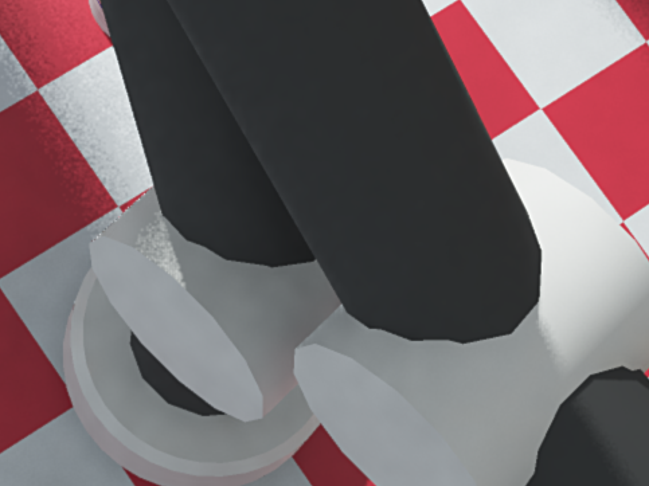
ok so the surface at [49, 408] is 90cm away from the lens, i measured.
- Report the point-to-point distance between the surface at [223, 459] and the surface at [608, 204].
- 19.9cm.
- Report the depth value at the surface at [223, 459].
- 87.1cm.
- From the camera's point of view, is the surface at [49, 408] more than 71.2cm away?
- Yep.
